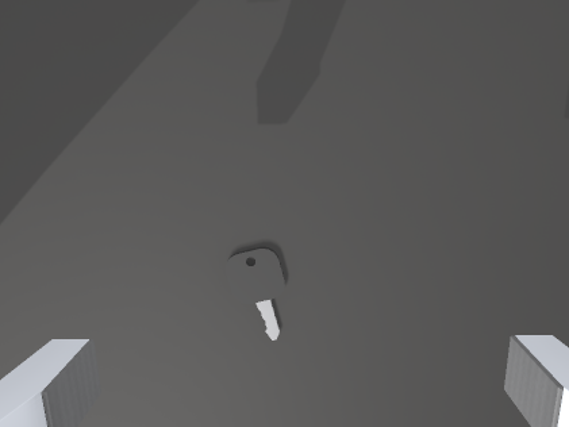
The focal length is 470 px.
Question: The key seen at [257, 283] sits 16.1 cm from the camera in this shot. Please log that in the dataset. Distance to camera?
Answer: 16.1 cm

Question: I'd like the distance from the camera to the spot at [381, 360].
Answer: ~16.9 cm

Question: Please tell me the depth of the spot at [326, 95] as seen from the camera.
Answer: ~15 cm

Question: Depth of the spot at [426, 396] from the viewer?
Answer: ~17.2 cm

